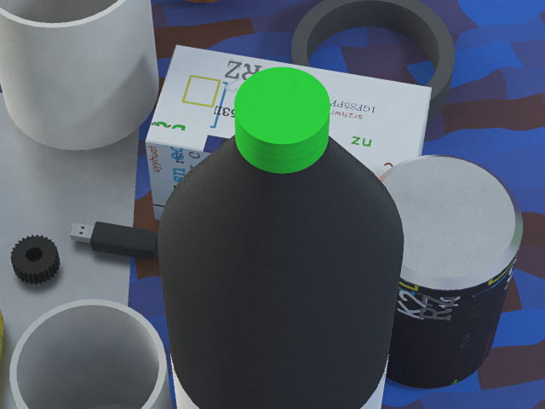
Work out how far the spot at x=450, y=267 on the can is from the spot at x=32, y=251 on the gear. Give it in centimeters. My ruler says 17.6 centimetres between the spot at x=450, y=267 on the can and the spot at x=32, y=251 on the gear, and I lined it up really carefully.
Straight line: 17.6 centimetres.
